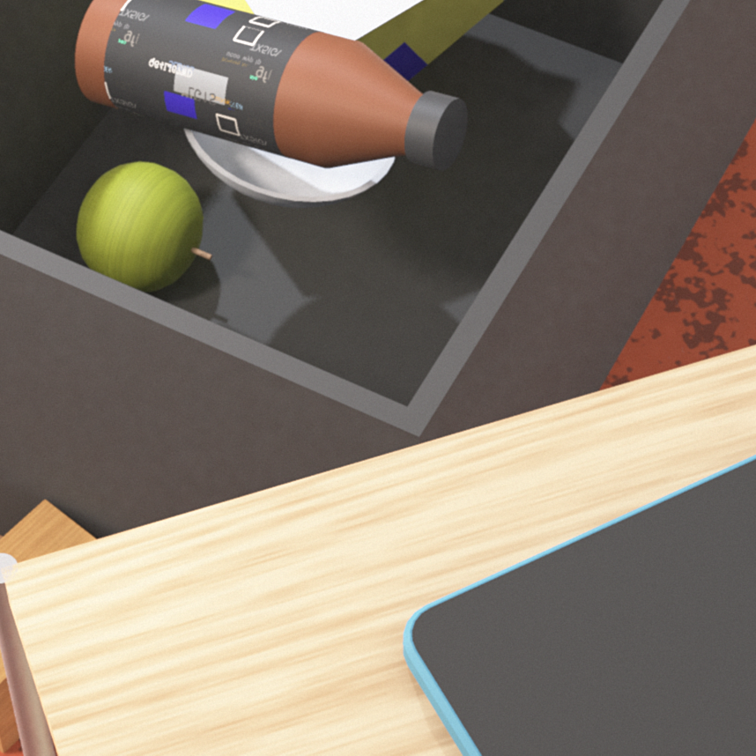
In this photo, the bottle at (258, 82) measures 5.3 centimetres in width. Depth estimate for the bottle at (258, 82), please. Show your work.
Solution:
Physical size ~ 5.3 cm, as given
Edges: (255, 148), (288, 23)
Size in pixels = sqrt((288 - 255)**2 + (148 - 23)**2) = 129 px
Focal length ~ 2440 px
Distance = focal length * physical size / size in pixels = 2440 * 5.3 / 129 = 100.2 cm
